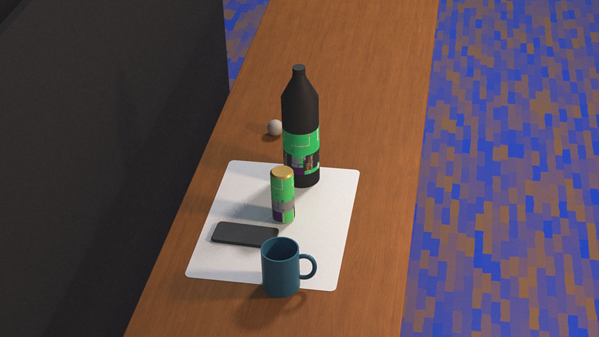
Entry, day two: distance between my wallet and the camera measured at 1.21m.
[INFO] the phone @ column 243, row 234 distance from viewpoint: 2.19m
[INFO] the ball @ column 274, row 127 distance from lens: 2.5m
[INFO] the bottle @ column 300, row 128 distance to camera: 2.24m
